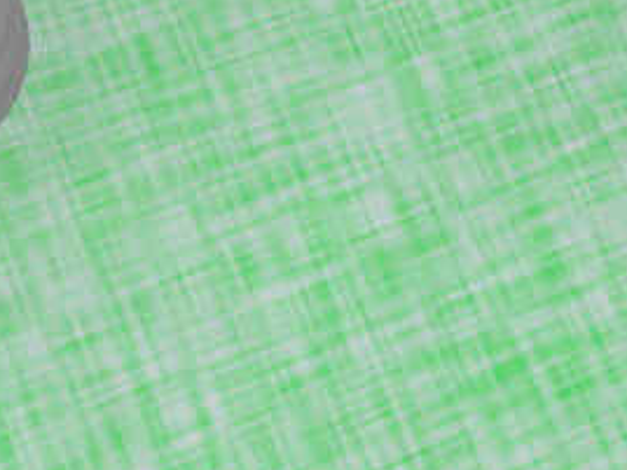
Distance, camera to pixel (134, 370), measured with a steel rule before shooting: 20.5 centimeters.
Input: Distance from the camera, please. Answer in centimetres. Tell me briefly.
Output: The distance between the lens and pixel (134, 370) is 20.5 centimeters.
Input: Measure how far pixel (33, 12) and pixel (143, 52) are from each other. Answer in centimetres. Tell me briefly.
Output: Measured in 3D, the distance from pixel (33, 12) to pixel (143, 52) is 2.6 centimeters.
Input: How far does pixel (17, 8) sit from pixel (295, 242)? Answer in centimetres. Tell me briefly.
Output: From pixel (295, 242) to pixel (17, 8) it is 7.4 centimeters.
